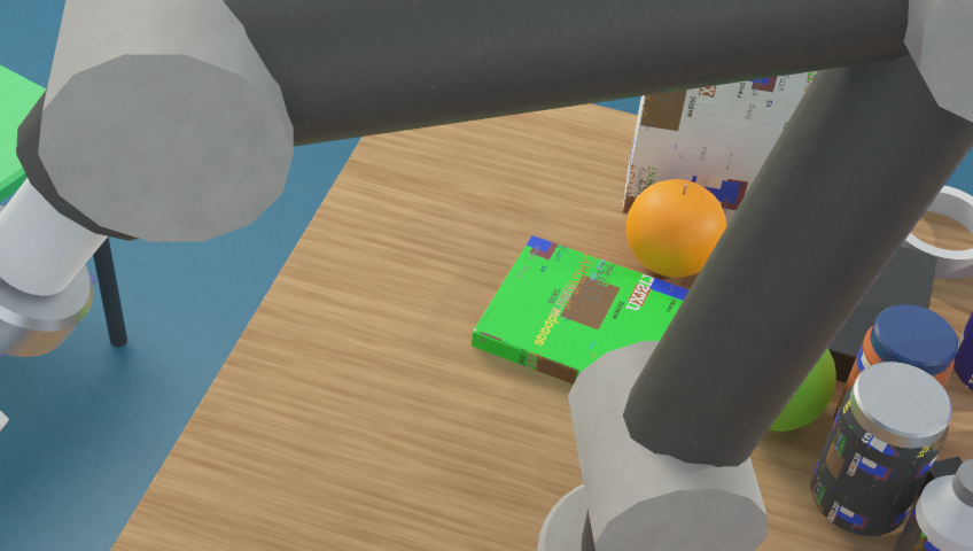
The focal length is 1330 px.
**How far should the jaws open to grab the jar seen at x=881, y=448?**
6.8 cm

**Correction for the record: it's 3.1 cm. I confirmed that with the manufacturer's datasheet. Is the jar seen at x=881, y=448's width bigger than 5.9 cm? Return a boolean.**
false

